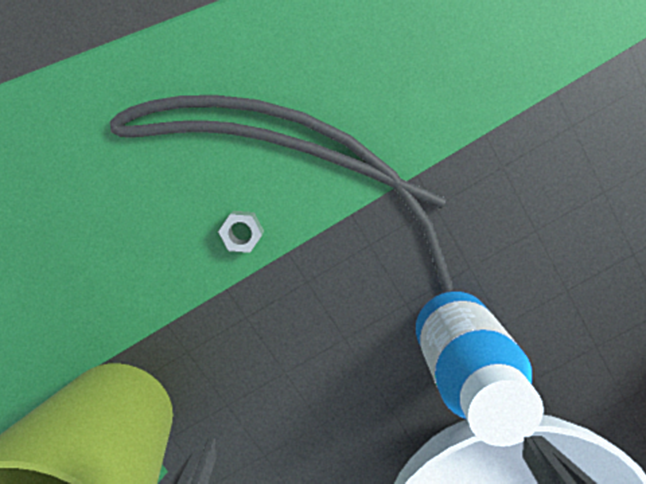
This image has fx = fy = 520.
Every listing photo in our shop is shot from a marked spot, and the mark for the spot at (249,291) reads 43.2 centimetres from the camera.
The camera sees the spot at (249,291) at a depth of 43.2 centimetres.
